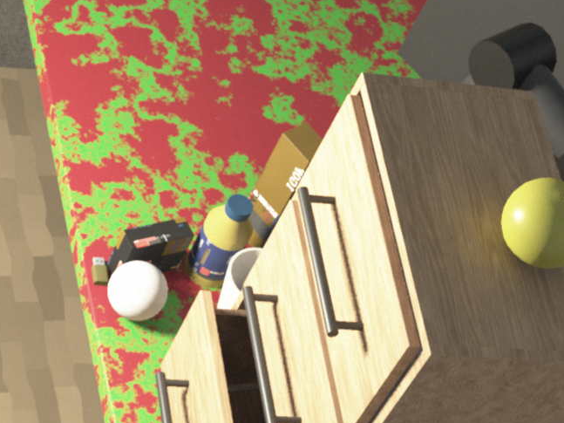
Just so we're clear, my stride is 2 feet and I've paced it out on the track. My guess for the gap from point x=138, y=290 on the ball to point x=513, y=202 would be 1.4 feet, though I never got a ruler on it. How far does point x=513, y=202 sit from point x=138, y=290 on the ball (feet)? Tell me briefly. Roughly 1.9 feet.
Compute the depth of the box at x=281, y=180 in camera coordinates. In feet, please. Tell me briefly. Close to 7.2 feet.
